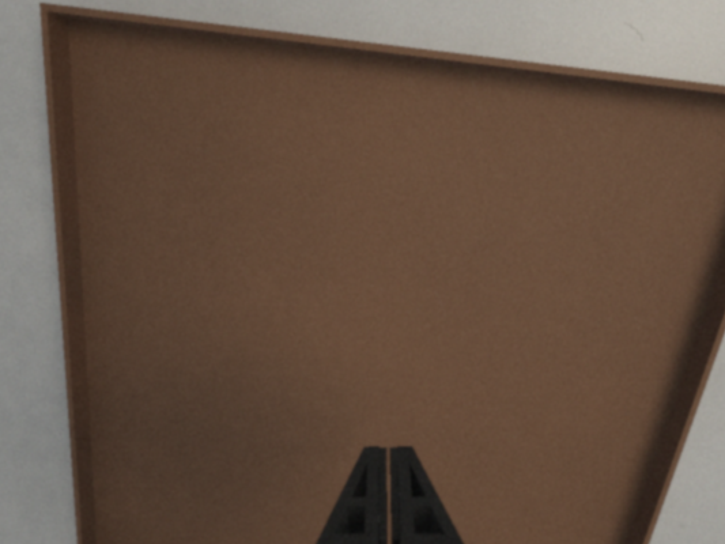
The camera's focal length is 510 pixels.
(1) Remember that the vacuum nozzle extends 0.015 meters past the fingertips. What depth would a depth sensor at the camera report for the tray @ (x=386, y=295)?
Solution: 0.211 meters
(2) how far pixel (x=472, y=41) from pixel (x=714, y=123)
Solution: 0.092 meters
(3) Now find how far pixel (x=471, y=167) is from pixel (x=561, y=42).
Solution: 0.052 meters
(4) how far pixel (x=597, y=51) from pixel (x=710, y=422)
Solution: 0.162 meters
